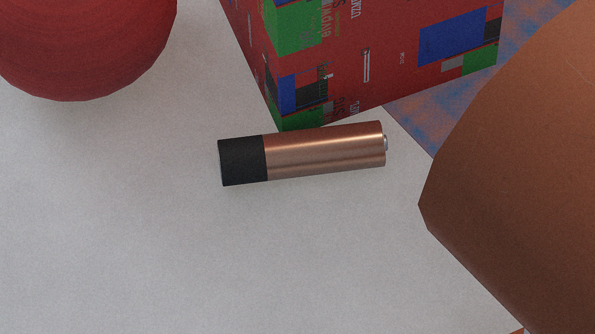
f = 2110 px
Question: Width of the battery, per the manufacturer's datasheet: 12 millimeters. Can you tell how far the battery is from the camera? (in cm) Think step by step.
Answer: Physical size ≈ 1.2 cm, as given
Edge pixels: (300, 129), (306, 176)
Size in pixels = sqrt((306 - 300)^2 + (176 - 129)^2) = 47 px
Distance = focal length * physical size / size in pixels = 2110 * 1.2 / 47 = 53.9 cm
